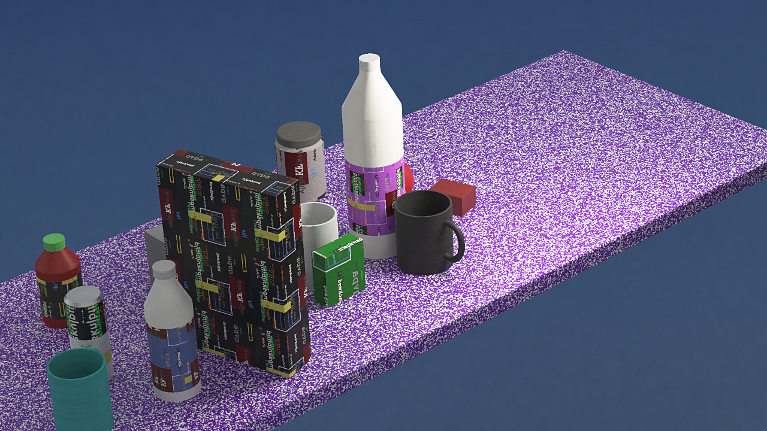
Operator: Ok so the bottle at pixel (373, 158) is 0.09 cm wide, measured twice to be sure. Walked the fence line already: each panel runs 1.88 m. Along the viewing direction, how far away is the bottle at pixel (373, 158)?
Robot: 2.79 m
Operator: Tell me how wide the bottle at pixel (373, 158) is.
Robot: About 0.09 m, going by the photo. Is 0.09 cm a typo?
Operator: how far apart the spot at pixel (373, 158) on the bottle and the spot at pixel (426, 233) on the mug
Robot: 0.13 m
